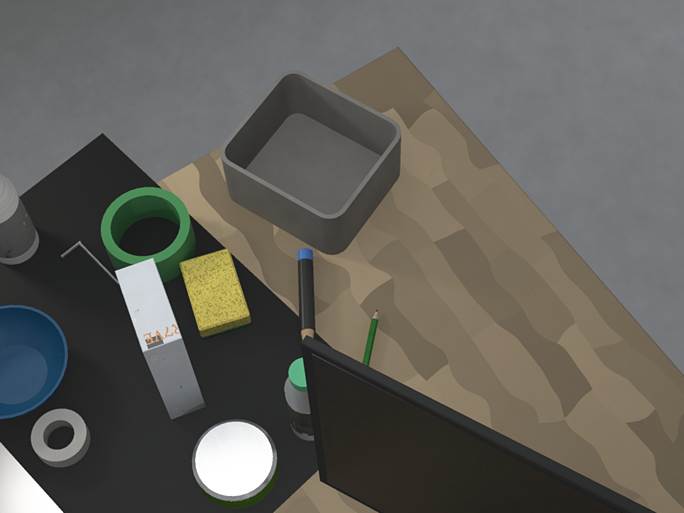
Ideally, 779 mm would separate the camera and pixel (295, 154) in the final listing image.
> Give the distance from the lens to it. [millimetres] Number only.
1447
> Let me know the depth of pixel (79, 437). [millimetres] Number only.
1275
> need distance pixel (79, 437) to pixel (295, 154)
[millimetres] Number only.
408
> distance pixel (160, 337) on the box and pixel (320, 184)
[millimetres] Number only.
348
